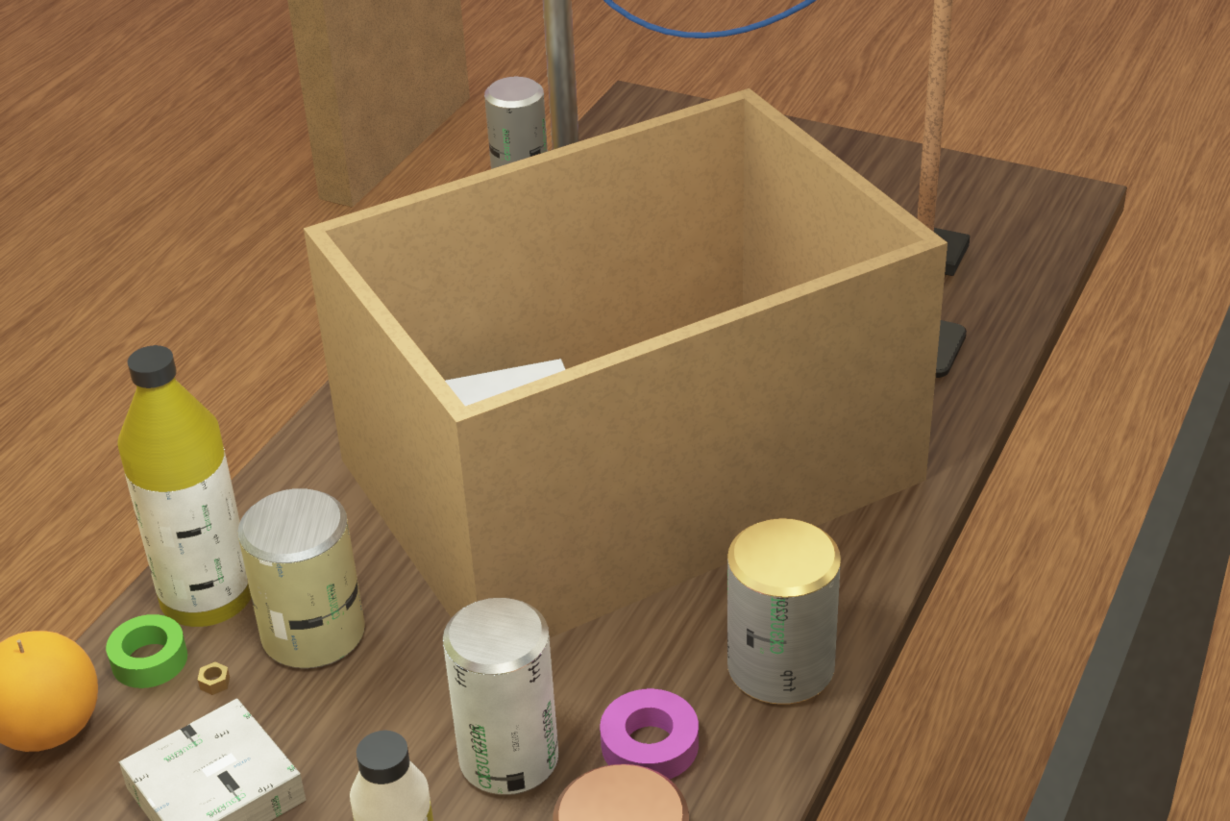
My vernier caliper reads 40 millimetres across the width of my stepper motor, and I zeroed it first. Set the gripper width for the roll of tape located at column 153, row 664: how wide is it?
roughly 52 millimetres
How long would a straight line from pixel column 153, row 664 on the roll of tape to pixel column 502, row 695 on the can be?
Around 287 millimetres, point to point.
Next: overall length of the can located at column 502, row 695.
133 millimetres, roughly.
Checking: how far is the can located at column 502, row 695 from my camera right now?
Estimated at 1158 millimetres.
